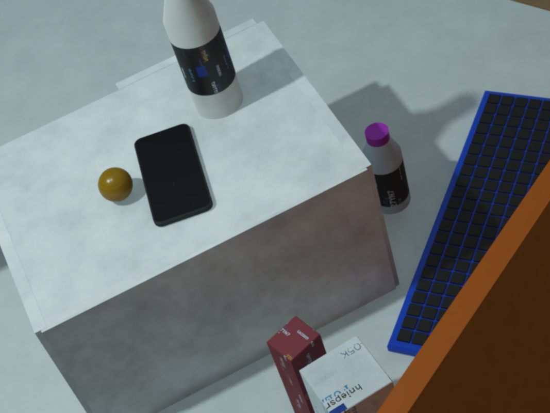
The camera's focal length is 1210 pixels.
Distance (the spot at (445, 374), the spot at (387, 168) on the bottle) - 63 cm
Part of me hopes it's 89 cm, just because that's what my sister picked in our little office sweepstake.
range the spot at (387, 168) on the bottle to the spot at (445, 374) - 63 cm
